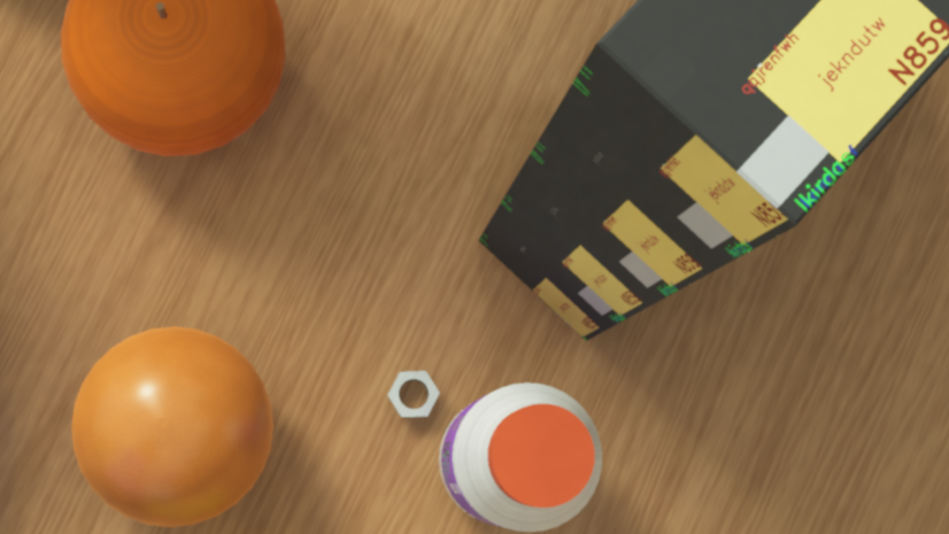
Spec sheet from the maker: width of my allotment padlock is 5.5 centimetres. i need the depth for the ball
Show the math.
Physical span ≈ 6.4 cm
Opposite edges: (77, 458), (267, 395)
Span in the image = √((267 − 77)² + (458 − 395)²) = 200 px
Focal length ≈ 1560 px
Distance = focal length × physical span / span in the image = 1560 × 6.4 / 200 = 49.9 cm
